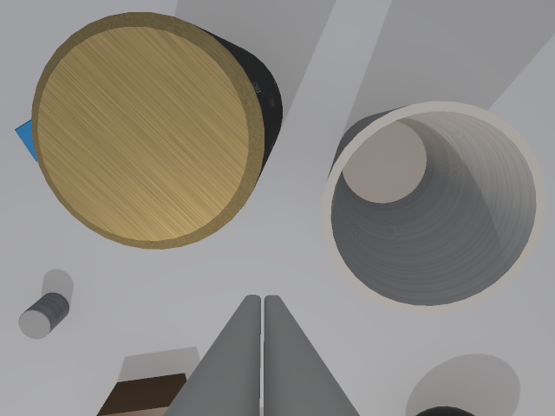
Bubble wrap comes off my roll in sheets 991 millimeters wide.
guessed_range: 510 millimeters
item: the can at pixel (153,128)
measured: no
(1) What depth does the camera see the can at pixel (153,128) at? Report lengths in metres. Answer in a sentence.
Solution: The scene depth at the can at pixel (153,128) is 0.132 m.
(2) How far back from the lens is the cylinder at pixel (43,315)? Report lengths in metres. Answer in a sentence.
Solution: The camera is separated from the cylinder at pixel (43,315) by 0.261 m.
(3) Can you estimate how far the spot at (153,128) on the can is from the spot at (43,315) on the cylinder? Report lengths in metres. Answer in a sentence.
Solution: Measured in 3D, the distance from the spot at (43,315) on the cylinder to the spot at (153,128) on the can is 0.176 m.
